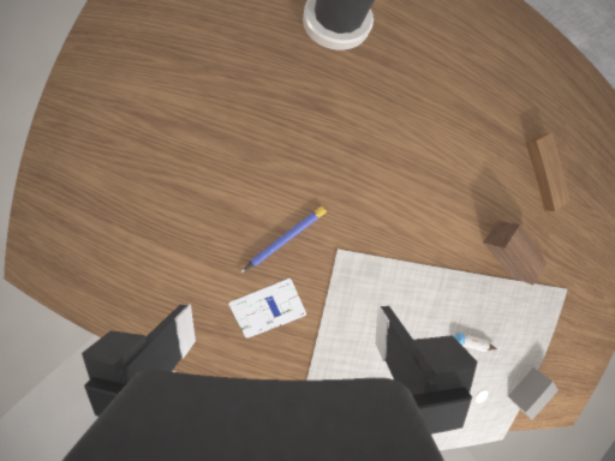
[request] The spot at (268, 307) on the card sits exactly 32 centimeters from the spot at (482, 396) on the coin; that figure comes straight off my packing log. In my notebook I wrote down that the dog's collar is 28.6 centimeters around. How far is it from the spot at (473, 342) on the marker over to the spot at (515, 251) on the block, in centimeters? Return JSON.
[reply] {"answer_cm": 11.6}
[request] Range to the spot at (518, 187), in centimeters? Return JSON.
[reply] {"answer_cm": 30.8}
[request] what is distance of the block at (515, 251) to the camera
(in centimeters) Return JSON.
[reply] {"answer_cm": 27.4}
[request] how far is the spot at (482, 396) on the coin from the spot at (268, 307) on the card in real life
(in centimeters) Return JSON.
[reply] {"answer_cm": 32}
